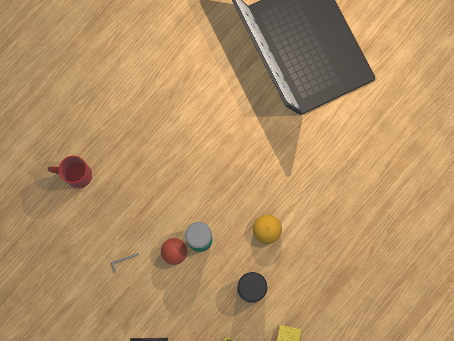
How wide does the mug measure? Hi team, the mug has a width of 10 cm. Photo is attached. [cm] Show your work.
Real size ≈ 10.0 cm (your figure)
No estimate is needed, so the answer is 10.0 cm.
